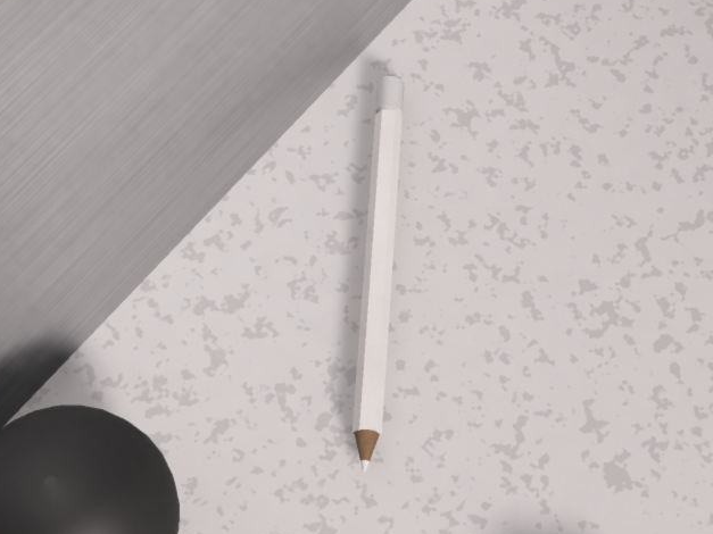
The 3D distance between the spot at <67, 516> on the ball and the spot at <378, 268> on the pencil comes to 12.5 cm.
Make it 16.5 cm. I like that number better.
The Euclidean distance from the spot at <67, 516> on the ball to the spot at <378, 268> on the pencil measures 12.5 cm.
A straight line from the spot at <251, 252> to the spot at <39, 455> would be 10.9 cm long.
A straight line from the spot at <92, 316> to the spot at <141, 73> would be 9.4 cm long.
